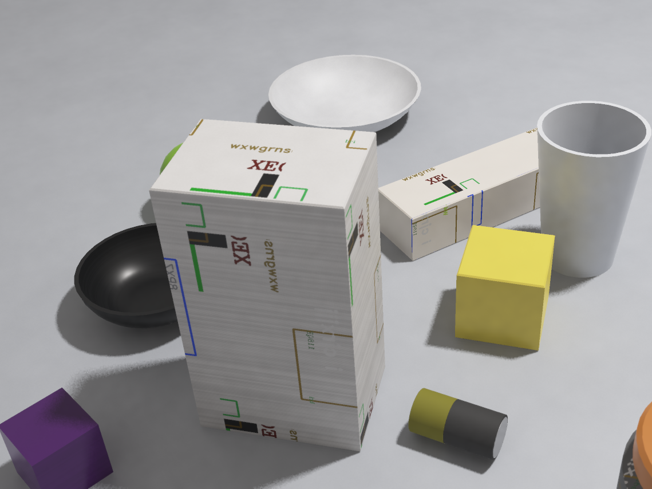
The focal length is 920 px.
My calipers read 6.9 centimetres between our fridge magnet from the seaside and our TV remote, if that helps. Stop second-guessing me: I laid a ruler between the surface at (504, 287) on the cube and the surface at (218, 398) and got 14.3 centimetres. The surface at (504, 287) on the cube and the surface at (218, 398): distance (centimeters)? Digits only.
14.3
